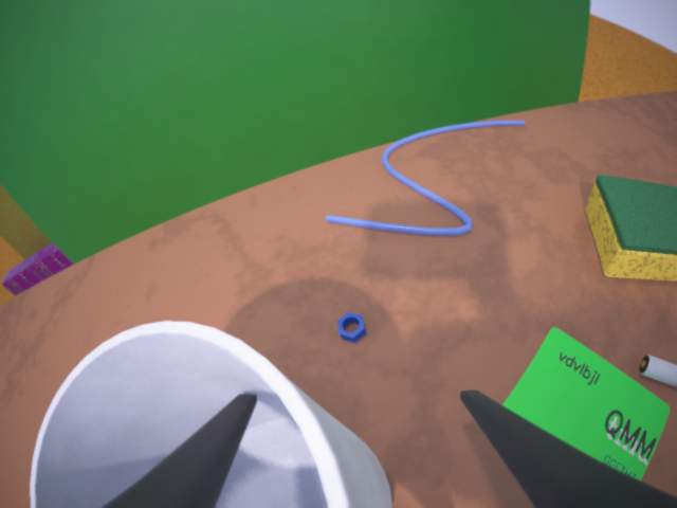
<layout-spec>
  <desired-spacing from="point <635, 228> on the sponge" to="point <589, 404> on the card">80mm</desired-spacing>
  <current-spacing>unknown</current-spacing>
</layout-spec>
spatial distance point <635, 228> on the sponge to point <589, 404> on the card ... 96mm
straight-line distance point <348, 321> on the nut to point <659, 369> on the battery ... 167mm
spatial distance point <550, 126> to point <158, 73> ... 500mm
